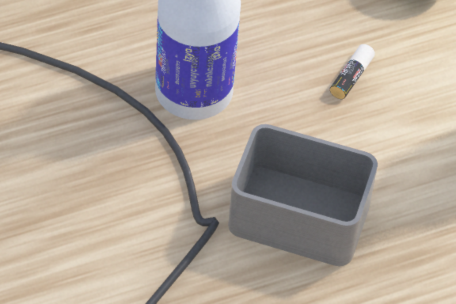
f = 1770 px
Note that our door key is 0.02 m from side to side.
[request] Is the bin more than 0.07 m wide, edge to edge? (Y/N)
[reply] Y
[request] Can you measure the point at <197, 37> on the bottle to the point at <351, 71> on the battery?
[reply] 0.15 m
